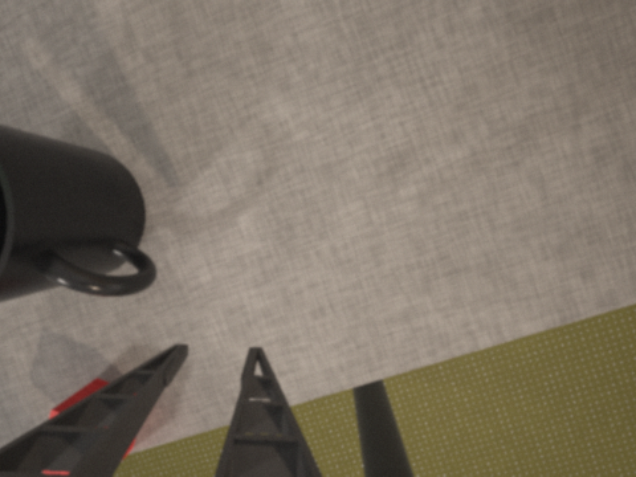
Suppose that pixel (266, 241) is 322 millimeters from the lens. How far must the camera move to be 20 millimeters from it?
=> Going by the figure you gave, it's 302 millimeters.
